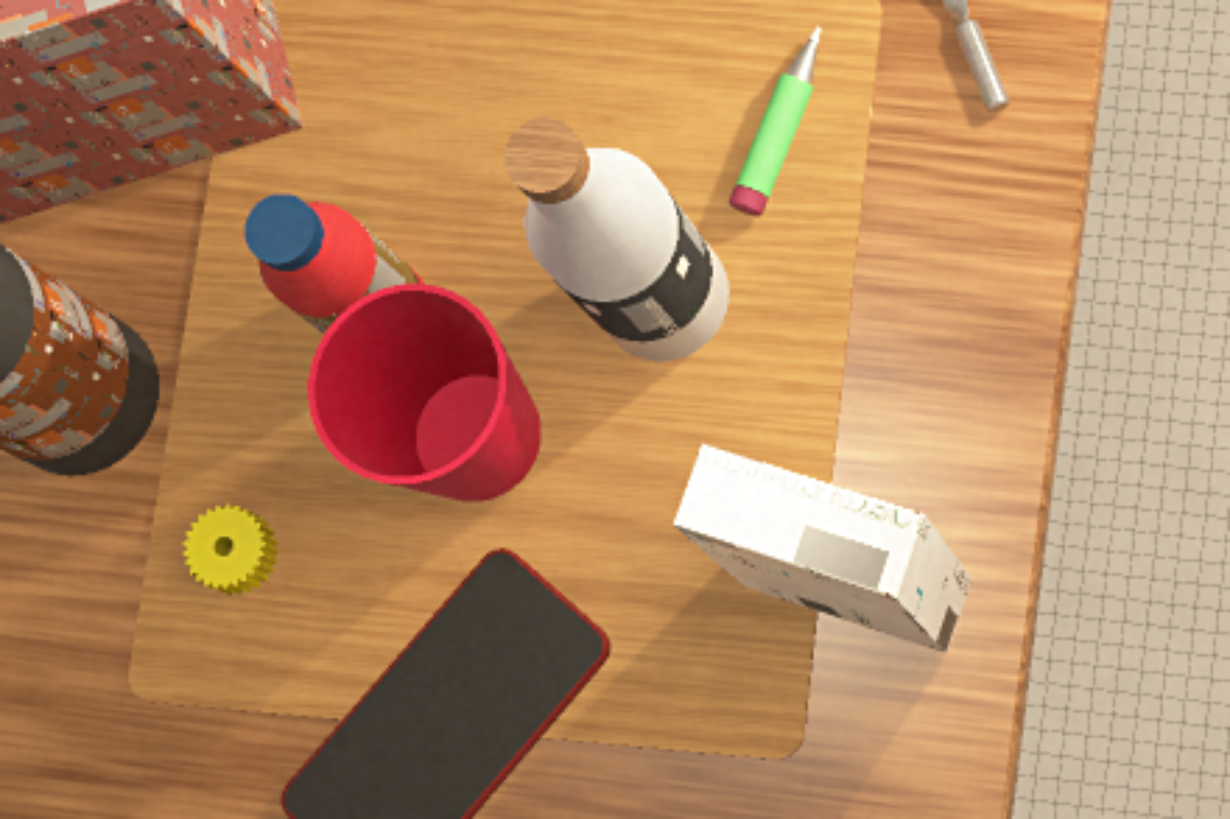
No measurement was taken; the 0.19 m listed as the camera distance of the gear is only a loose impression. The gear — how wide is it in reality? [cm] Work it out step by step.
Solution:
Depth ≈ 147.3 cm
Opposite edges: (187, 535), (275, 564)
Size in the image = √((275 − 187)² + (564 − 535)²) = 93 px
Focal length ≈ 3320 px
Real size = depth × size in the image / focal length = 147.3 × 93 / 3320 = 4.1 cm
